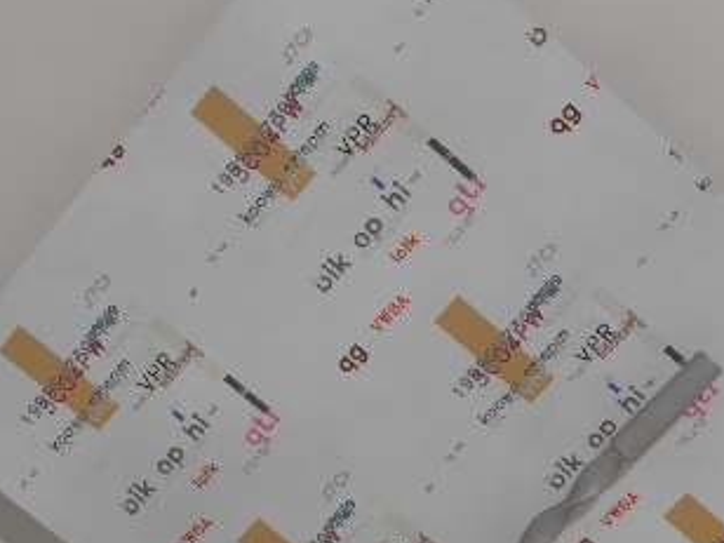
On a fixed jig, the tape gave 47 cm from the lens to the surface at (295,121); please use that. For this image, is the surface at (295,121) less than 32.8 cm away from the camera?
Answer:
nope
